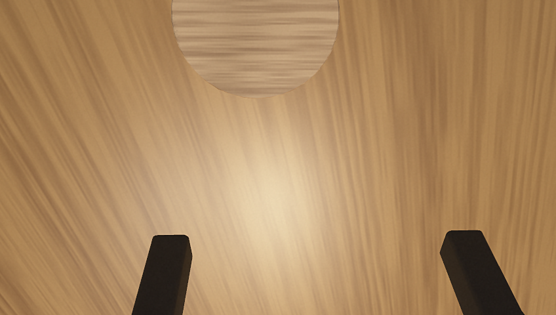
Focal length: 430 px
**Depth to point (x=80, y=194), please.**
approx. 19.3 centimeters

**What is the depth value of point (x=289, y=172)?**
approx. 19 centimeters

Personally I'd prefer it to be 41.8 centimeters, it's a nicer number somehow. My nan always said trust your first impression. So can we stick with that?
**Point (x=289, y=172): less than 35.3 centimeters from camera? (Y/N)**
Y

